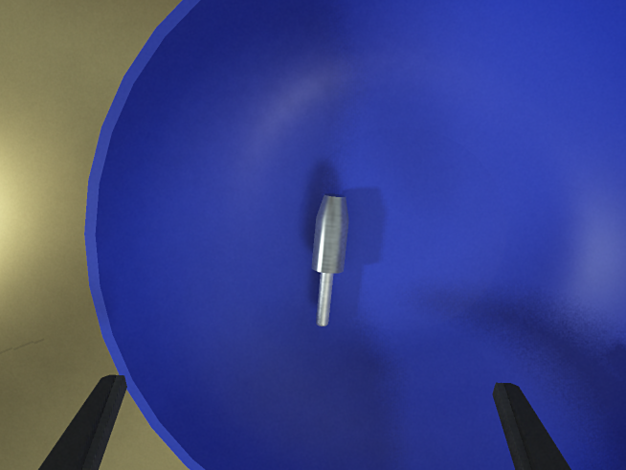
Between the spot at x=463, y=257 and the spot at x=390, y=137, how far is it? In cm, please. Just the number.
4.3

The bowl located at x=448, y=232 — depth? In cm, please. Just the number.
17.8

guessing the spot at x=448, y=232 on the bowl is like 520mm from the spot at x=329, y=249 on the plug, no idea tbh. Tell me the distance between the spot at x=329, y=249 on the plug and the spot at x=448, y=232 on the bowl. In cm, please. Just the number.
3.6

